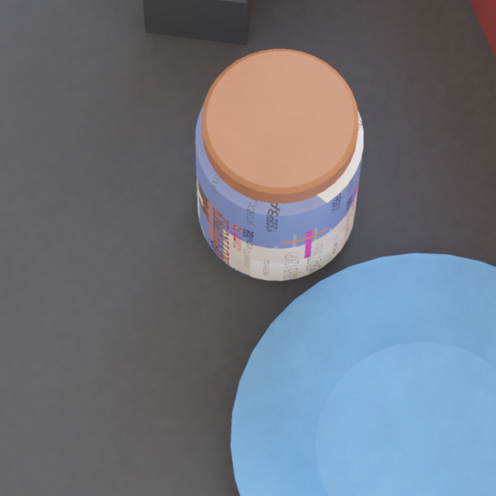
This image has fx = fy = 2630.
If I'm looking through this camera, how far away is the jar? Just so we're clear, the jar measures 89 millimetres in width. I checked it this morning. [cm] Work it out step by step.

True span ≈ 8.9 cm (as stated)
Opposite edges: (196, 164), (360, 164)
Span in the image = 360 - 196 = 164 px
Depth = focal length * true span / span in the image = 2630 * 8.9 / 164 = 142.7 cm
